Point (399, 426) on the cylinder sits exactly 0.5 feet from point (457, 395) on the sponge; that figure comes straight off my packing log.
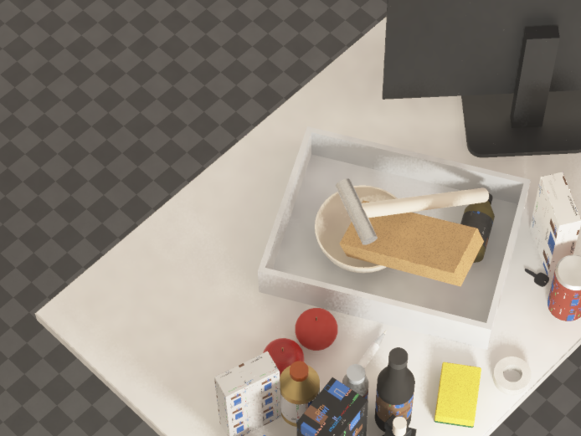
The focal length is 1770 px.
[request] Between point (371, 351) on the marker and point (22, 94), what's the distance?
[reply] 4.4 feet
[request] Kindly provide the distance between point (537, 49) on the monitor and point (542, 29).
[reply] 0.1 feet
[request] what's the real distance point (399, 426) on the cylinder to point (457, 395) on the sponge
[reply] 0.5 feet
